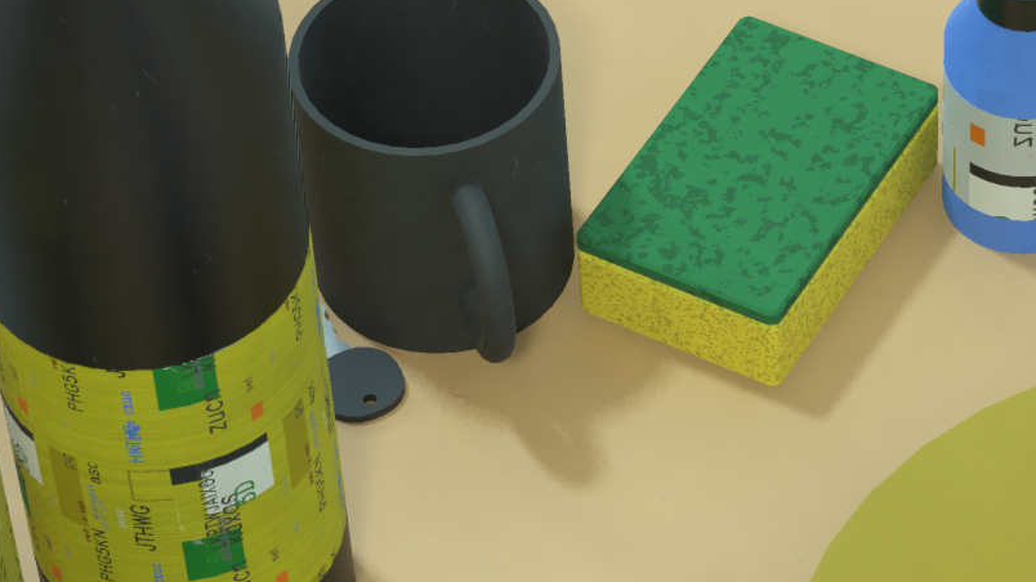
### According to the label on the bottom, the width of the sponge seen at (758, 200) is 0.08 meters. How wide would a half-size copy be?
0.04 meters.

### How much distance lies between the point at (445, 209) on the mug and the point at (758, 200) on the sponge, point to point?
Approx. 0.11 meters.

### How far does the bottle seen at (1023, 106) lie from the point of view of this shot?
Approx. 1.59 meters.

